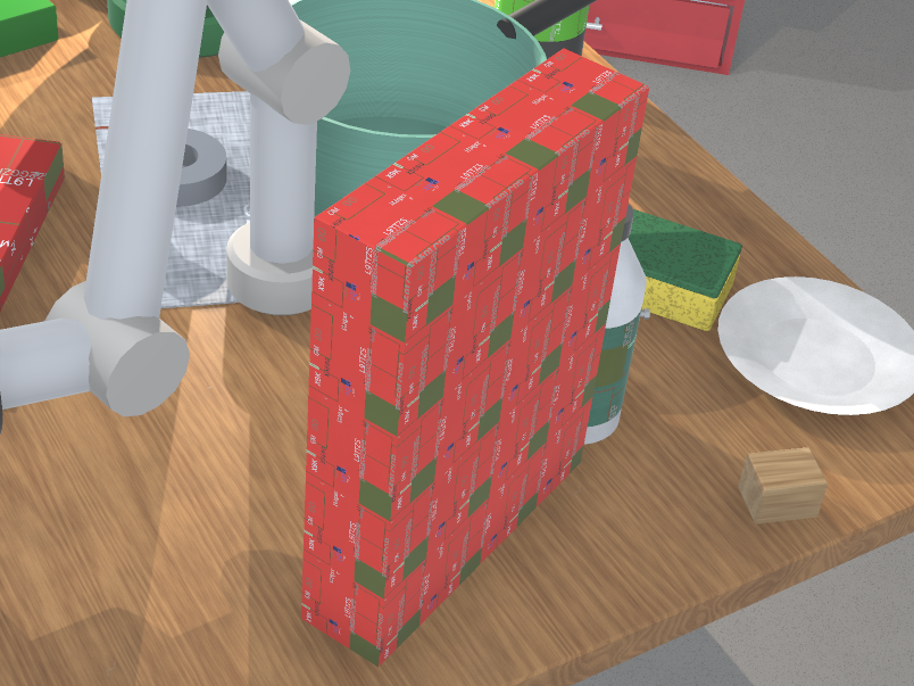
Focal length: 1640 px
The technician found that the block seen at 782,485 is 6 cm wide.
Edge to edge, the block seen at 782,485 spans 6 cm.
